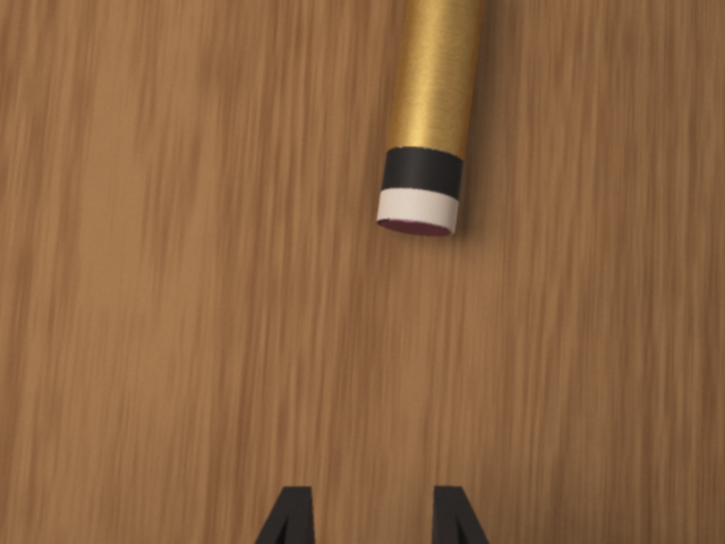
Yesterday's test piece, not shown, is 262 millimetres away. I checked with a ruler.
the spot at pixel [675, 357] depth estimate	199 millimetres
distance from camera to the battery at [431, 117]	176 millimetres
